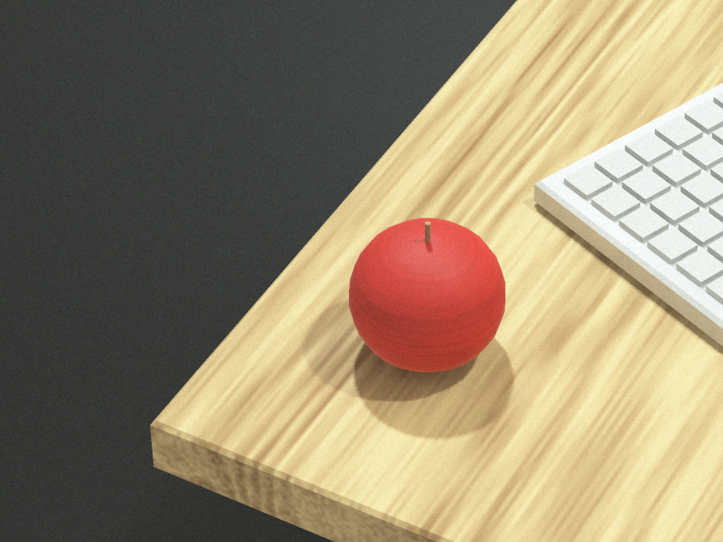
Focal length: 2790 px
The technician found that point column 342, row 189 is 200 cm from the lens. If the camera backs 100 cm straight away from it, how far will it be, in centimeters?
300 cm
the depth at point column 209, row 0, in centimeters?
171.8 cm
